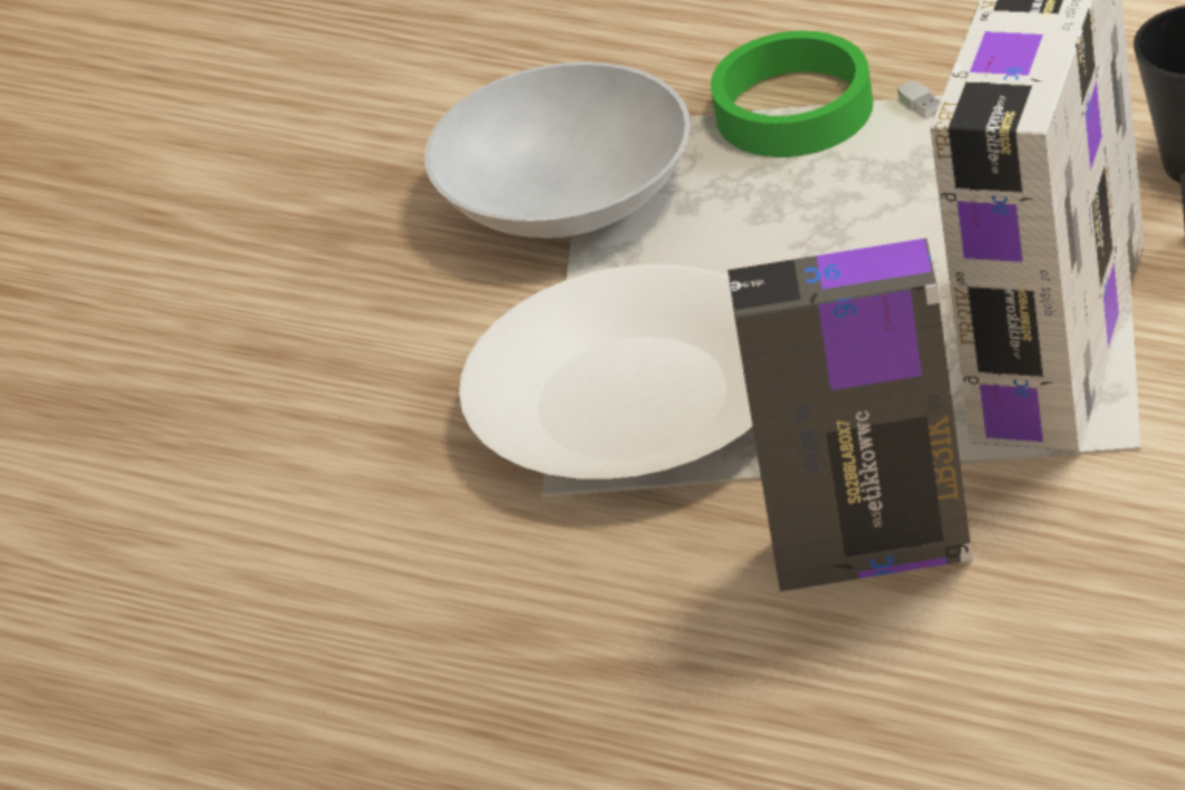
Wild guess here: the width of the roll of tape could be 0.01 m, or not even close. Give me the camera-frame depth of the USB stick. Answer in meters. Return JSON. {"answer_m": 2.38}
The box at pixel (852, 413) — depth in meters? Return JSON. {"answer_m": 2.01}
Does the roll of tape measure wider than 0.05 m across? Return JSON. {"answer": true}
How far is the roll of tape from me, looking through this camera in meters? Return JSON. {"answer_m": 2.35}
